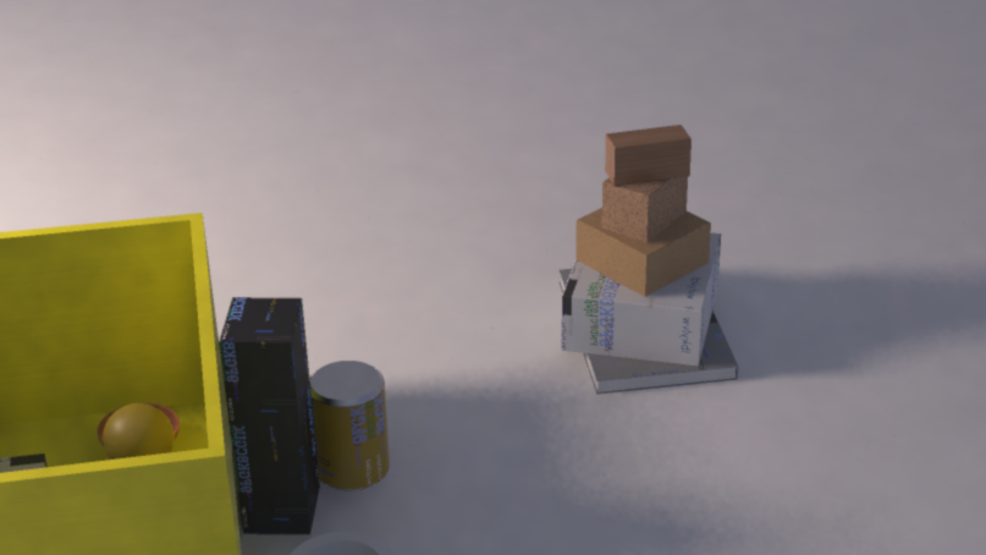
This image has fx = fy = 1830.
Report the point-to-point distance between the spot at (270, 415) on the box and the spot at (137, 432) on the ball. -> Roughly 0.16 m in a straight line.
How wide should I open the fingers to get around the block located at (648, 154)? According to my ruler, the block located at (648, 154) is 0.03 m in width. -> 0.03 m
